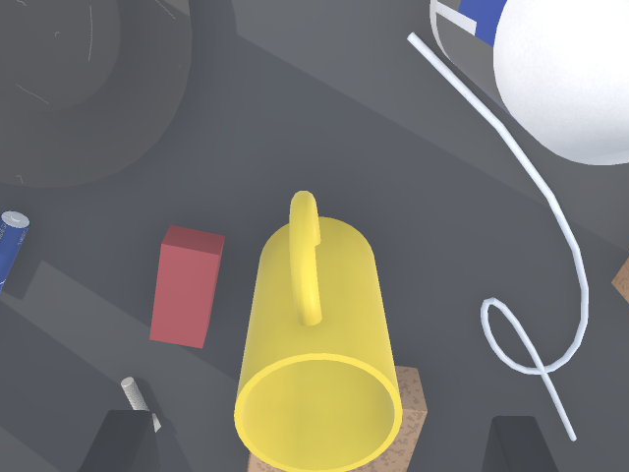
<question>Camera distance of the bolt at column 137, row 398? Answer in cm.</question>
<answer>34.7 cm</answer>
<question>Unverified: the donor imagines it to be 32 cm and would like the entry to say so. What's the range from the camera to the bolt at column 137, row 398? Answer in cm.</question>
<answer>34.7 cm</answer>
